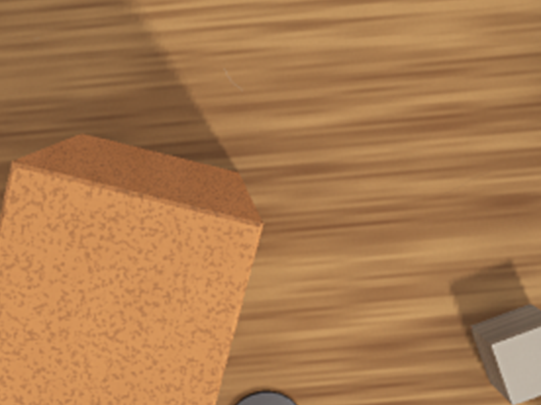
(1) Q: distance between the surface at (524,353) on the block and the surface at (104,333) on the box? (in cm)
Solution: 13.8
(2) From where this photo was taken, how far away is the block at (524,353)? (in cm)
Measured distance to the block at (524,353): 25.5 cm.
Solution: 25.5
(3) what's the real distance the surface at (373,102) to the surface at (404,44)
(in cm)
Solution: 1.9
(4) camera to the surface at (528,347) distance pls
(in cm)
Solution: 25.5
